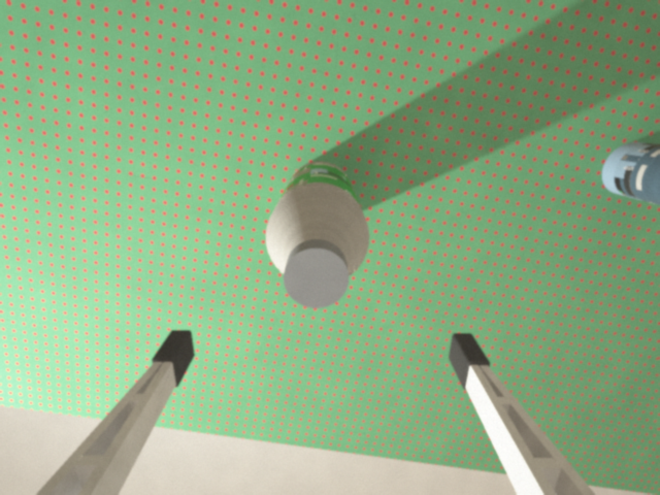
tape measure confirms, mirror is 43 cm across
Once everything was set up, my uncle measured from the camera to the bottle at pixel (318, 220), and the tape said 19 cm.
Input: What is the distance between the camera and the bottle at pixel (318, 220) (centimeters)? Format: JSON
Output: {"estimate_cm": 19}
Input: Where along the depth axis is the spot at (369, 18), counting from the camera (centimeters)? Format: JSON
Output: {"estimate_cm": 29}
